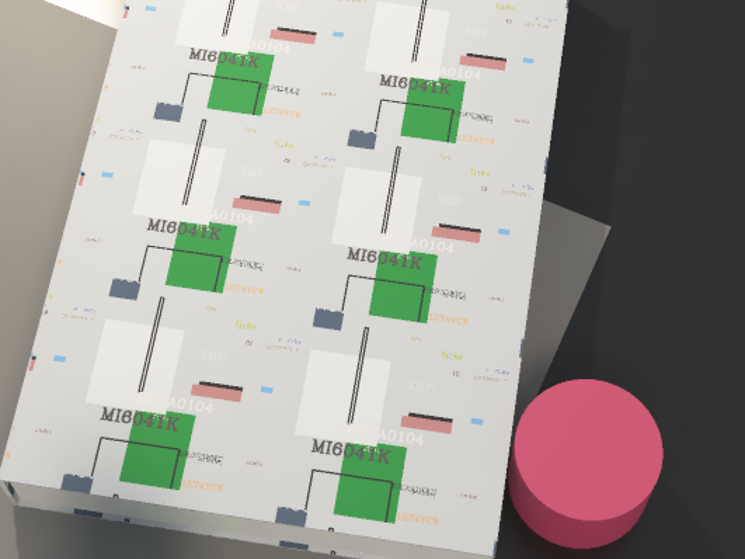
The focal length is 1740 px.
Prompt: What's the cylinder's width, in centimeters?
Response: Approx. 5 cm.

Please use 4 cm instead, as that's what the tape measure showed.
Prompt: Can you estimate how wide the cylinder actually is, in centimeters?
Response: 4 cm.

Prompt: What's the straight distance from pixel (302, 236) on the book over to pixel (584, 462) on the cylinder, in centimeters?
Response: Approx. 11 cm.

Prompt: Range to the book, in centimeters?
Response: Approx. 52 cm.

